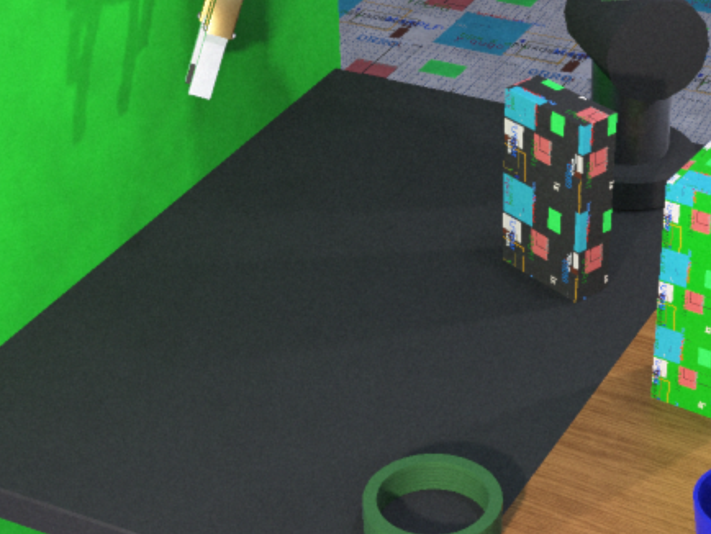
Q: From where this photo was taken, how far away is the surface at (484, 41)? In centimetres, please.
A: ~322.9 centimeters
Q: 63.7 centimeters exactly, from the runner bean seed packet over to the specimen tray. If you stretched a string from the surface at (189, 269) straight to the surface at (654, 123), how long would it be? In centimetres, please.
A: ~42.5 centimeters
